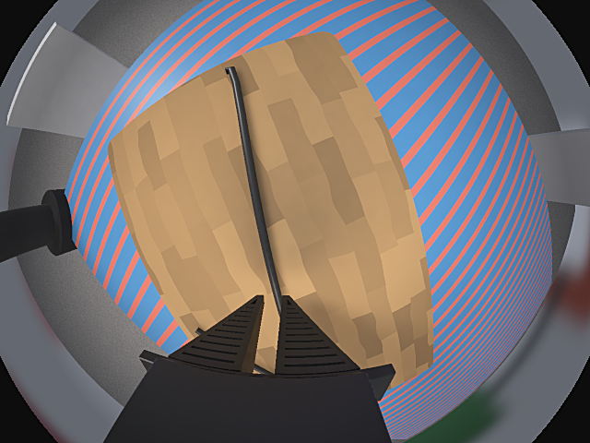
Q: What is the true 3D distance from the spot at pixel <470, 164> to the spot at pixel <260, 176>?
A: 203 millimetres
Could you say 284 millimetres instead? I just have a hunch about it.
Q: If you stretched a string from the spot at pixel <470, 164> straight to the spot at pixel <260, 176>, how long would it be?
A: 203 millimetres
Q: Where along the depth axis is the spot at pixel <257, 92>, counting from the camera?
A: 131 millimetres
